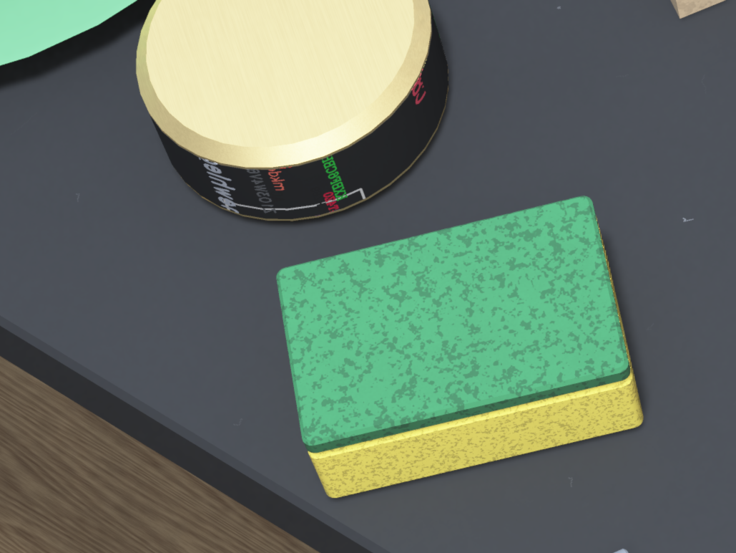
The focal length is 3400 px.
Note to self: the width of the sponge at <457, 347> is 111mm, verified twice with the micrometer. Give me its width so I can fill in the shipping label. Based on your figure, 111mm.
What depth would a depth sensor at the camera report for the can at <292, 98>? The depth is 1188mm.
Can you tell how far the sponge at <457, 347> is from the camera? That's 1125mm.
